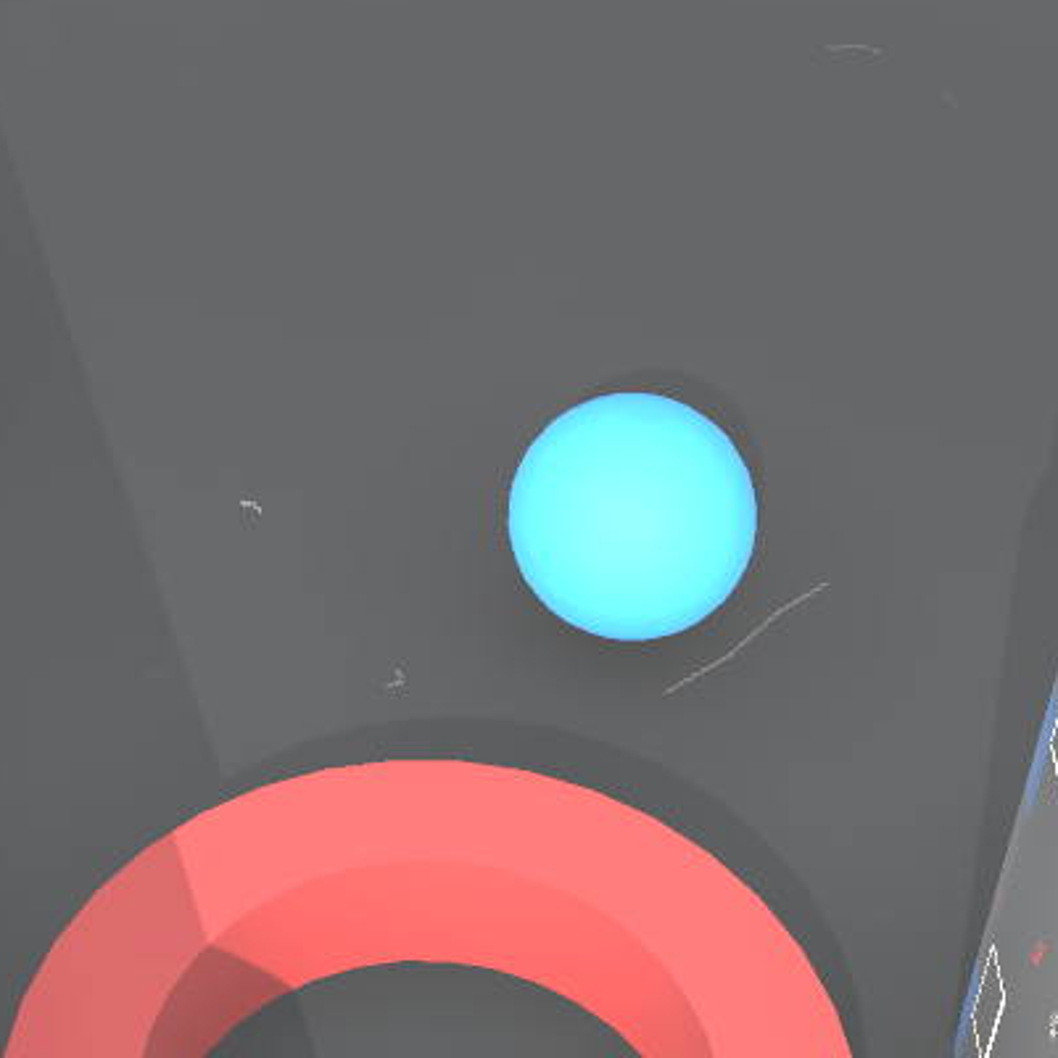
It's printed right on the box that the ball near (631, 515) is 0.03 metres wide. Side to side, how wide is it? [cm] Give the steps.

Real size = 3.0 cm, as given
No estimate is needed, so the answer is 3.0 cm.
